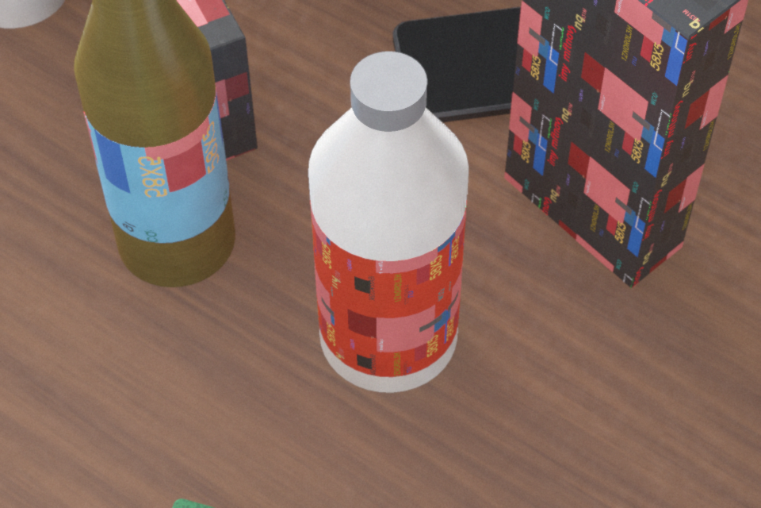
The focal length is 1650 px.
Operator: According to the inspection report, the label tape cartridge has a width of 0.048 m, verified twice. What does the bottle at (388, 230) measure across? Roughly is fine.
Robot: My estimate is 0.07 m.
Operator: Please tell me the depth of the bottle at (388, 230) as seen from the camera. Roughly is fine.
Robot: I'd say 0.68 m.
